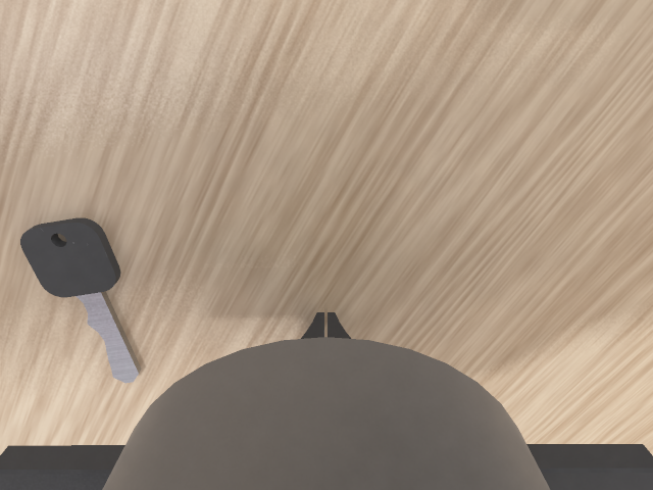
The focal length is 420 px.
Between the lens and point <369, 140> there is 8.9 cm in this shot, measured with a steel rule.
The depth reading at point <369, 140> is 8.9 cm.
